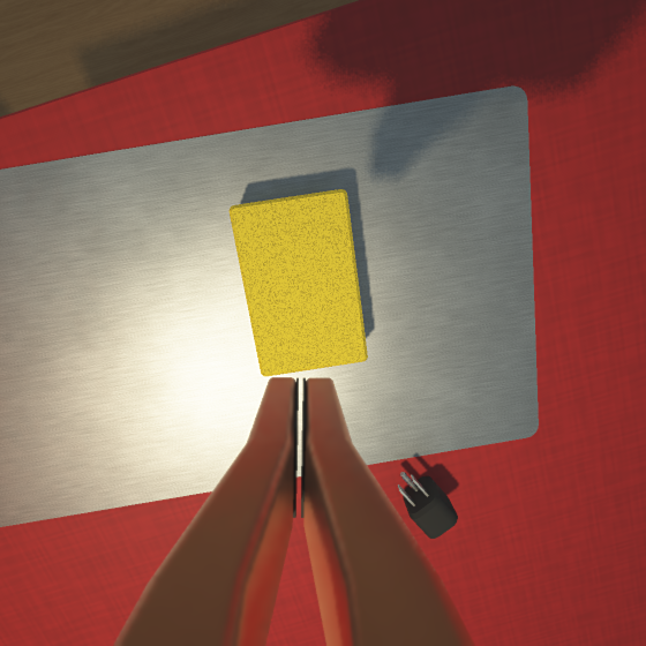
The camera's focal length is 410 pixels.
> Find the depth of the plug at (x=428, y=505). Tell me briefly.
About 11.9 inches from the camera.
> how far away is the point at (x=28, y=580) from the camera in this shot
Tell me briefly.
Around 13.4 inches.
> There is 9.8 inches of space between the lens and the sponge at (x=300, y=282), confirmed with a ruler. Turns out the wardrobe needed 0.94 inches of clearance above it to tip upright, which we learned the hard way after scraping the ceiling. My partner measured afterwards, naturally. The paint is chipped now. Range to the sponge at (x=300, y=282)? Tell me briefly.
9.8 inches, as you mentioned.
